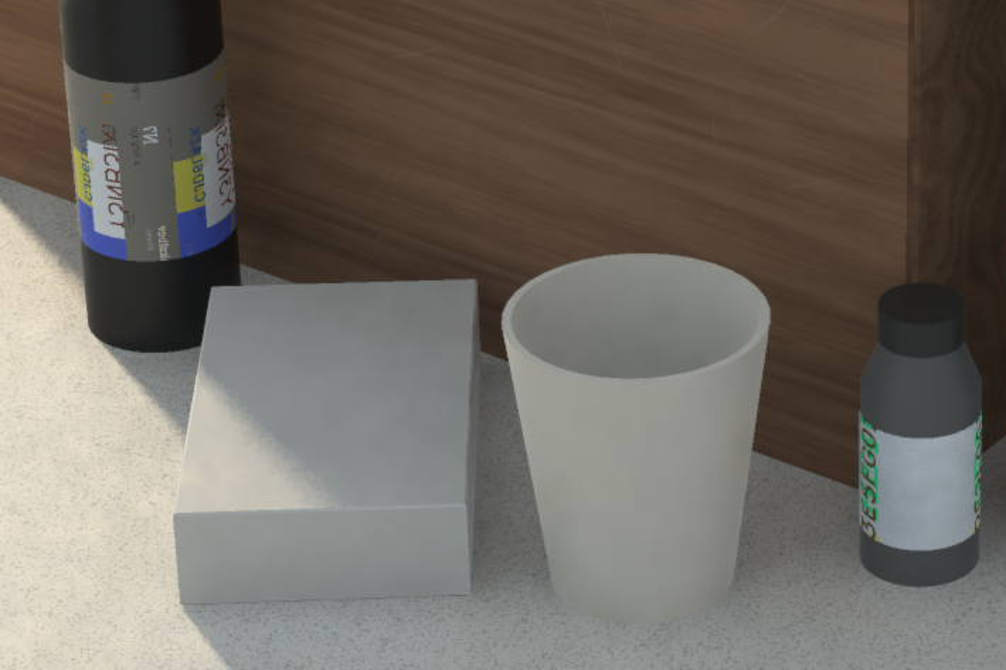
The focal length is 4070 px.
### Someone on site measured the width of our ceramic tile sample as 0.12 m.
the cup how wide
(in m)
0.08 m.

